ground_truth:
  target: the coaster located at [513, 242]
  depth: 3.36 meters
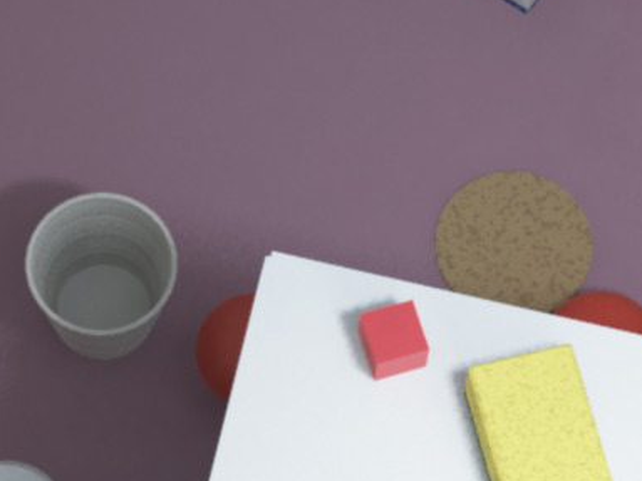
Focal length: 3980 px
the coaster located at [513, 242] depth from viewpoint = 3.36 meters
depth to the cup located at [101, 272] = 3.34 meters
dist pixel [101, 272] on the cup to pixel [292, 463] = 0.53 meters
